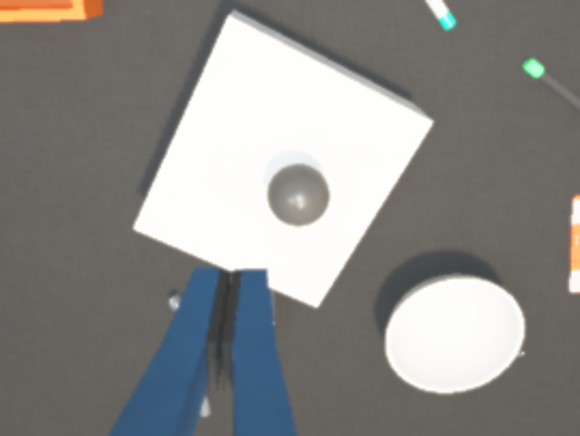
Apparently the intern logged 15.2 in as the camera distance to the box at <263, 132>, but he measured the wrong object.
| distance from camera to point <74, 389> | 19.3 in |
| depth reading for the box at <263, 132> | 13.7 in |
